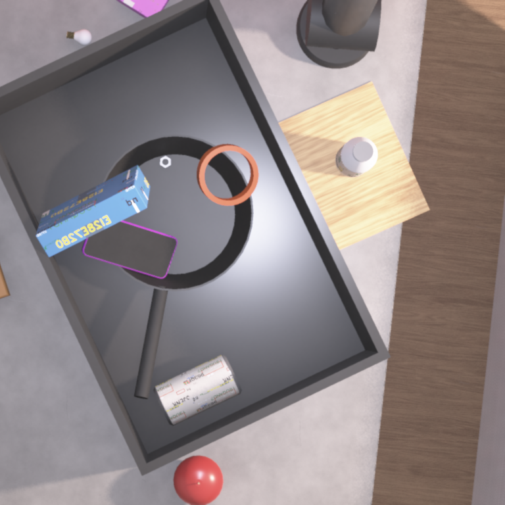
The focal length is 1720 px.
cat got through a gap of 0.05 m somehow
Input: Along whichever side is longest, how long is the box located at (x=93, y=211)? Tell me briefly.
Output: Approximately 0.18 m.
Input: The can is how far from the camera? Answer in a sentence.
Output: I'd estimate 2.6 m.
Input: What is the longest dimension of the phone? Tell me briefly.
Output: Roughly 0.13 m.
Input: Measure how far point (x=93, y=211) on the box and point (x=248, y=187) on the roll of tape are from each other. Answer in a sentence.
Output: It's about 0.27 m.
